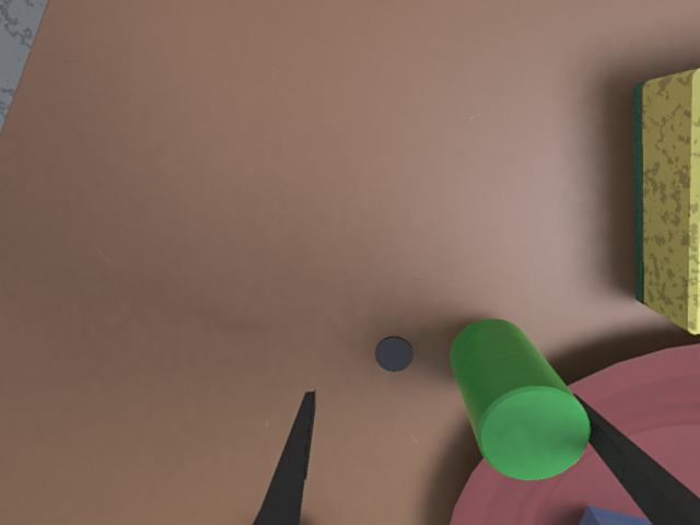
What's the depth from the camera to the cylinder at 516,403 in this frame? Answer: 5.9 in
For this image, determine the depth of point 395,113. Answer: 7.3 in
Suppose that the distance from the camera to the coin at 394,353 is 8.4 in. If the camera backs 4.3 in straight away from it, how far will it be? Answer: 12.7 in
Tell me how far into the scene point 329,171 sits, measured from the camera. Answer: 7.6 in
